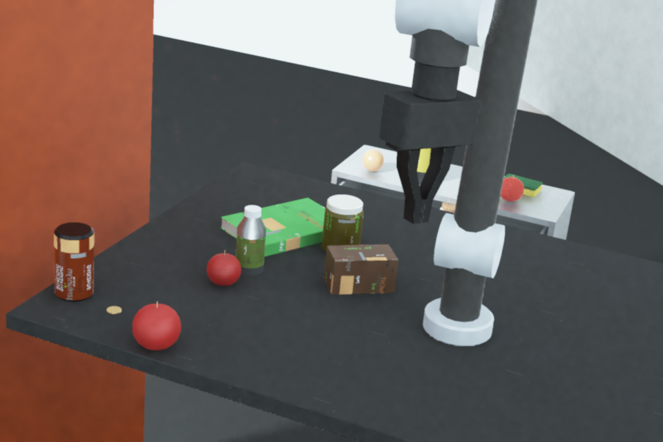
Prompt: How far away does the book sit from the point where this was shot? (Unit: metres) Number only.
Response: 2.23

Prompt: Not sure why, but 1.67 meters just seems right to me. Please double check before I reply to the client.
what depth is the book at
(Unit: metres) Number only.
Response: 2.23

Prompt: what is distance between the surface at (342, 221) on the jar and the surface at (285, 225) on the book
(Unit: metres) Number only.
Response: 0.15

